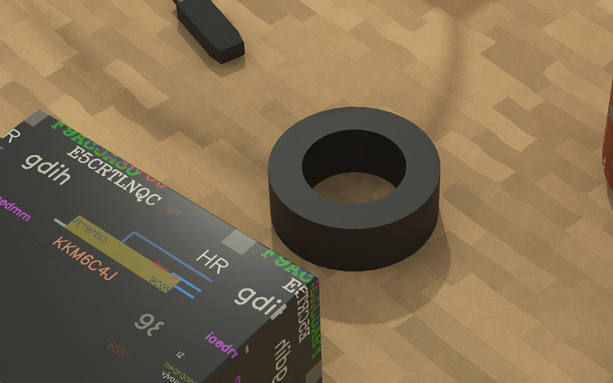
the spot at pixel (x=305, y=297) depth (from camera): 415 mm.
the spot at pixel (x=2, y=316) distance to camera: 409 mm.
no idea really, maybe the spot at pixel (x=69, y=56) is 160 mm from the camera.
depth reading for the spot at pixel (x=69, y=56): 574 mm.
